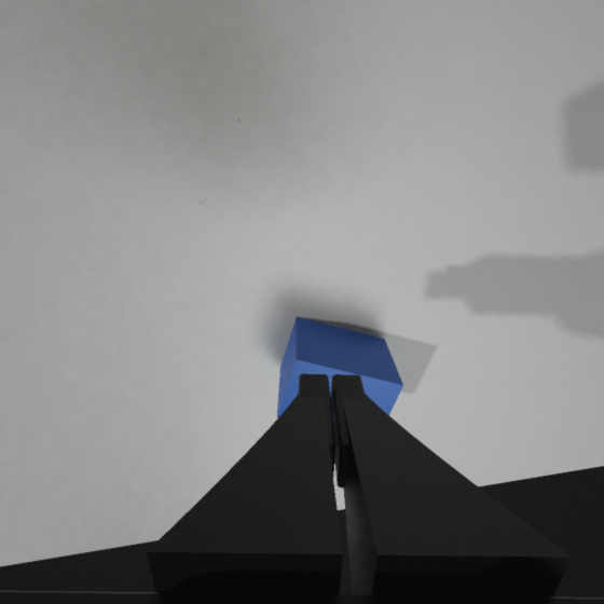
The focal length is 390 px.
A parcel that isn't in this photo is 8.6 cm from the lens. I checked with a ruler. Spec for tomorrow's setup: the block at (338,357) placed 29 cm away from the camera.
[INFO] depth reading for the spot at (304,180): 21.7 cm.
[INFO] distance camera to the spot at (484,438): 29.8 cm.
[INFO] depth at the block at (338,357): 22.1 cm.
